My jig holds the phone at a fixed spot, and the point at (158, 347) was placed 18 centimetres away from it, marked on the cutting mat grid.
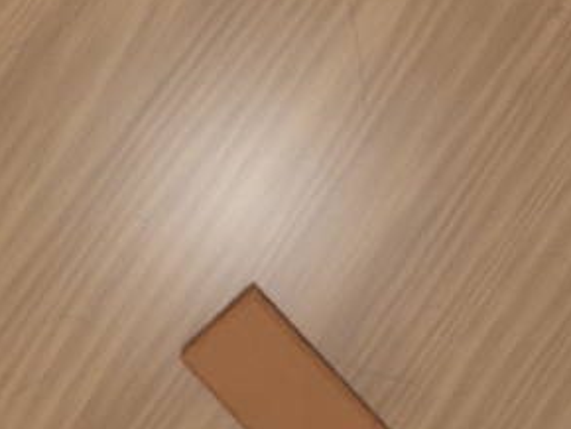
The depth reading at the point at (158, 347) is 18 centimetres.
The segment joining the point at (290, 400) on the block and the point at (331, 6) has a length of 7 centimetres.
